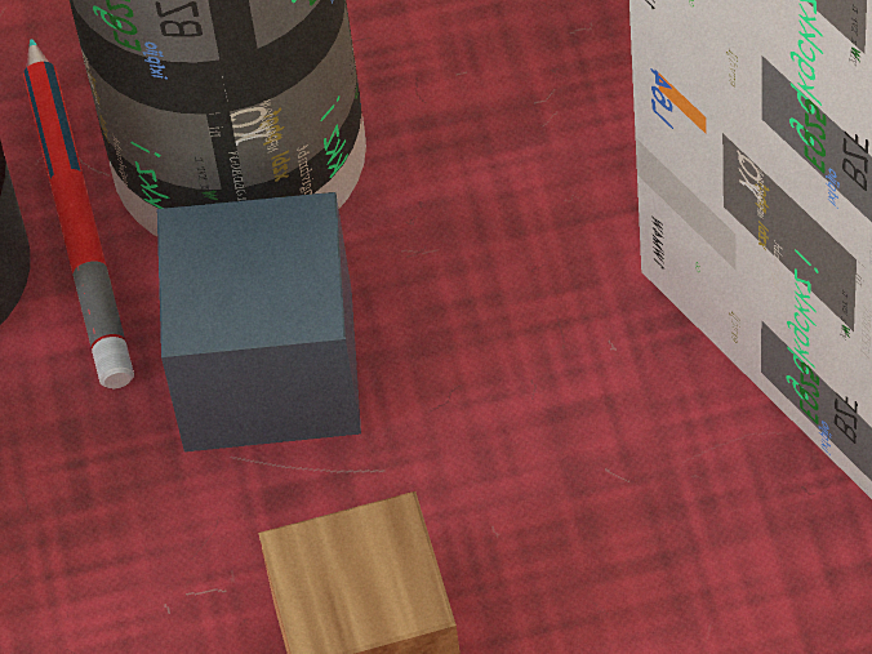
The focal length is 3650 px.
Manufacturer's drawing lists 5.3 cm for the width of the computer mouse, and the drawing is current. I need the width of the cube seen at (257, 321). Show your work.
Depth ≈ 88.7 cm
Edges: (160, 331), (353, 312)
Apparent size = sqrt((353 - 160)^2 + (331 - 312)^2) = 194 px
Physical size = depth * apparent size / focal length = 88.7 * 194 / 3650 = 4.7 cm
